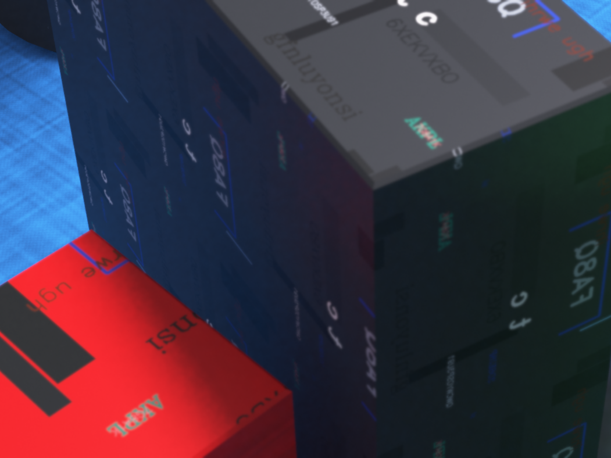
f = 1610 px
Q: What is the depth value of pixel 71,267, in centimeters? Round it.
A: 33 centimetres
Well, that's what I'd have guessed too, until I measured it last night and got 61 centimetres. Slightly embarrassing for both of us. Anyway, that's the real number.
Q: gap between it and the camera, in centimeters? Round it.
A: 61 centimetres
